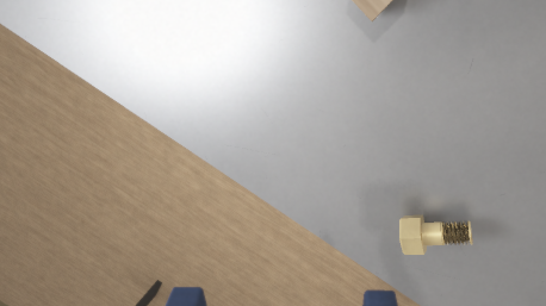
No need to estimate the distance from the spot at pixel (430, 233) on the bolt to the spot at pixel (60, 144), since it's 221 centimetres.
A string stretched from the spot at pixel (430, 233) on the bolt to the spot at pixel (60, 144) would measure 221 centimetres.
